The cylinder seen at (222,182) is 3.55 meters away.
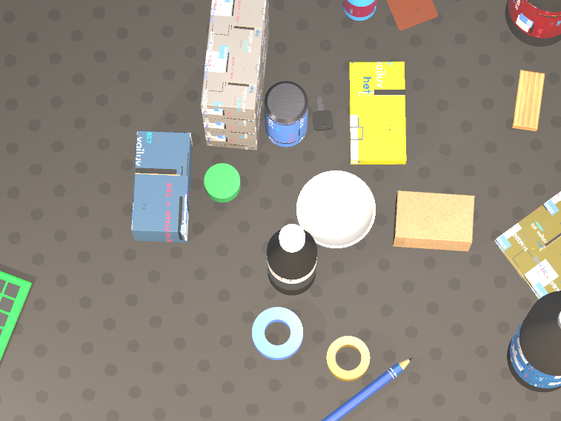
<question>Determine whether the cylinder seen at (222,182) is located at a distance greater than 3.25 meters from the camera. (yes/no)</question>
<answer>Yes</answer>
